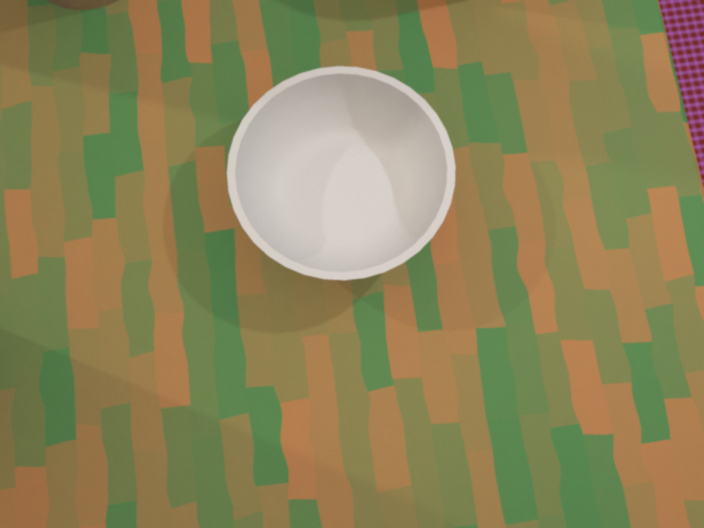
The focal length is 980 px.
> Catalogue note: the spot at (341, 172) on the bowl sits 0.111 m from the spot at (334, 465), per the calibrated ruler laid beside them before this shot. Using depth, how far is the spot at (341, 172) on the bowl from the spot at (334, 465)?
0.111 m
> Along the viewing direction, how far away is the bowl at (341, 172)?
0.379 m
